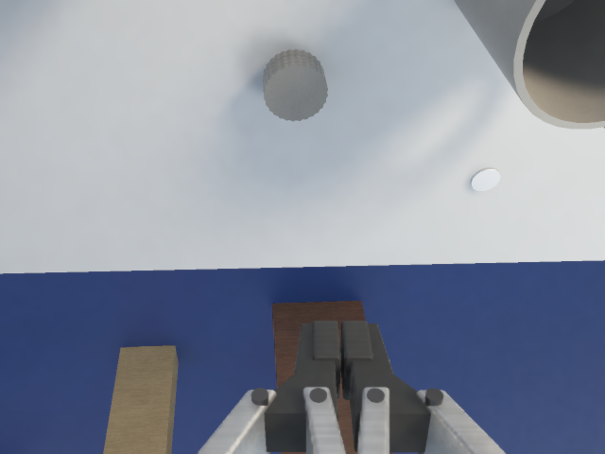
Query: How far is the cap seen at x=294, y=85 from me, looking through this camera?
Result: 0.249 meters
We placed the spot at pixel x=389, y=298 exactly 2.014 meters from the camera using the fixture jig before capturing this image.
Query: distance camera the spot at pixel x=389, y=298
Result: 2.014 meters
